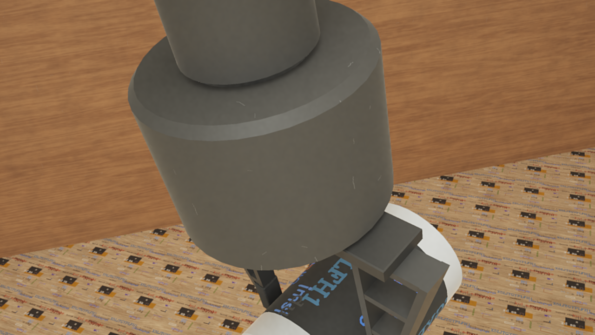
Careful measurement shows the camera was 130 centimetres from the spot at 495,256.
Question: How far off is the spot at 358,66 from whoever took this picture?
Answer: 11.8 centimetres

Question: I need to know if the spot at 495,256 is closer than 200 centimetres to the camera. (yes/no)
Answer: yes

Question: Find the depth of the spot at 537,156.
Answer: 161.8 centimetres

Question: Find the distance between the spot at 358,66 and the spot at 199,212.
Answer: 4.8 centimetres

